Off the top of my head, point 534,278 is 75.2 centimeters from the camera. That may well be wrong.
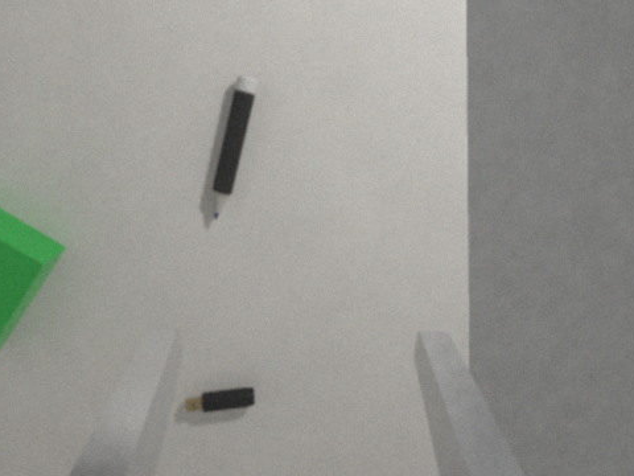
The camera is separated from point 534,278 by 145 centimeters.
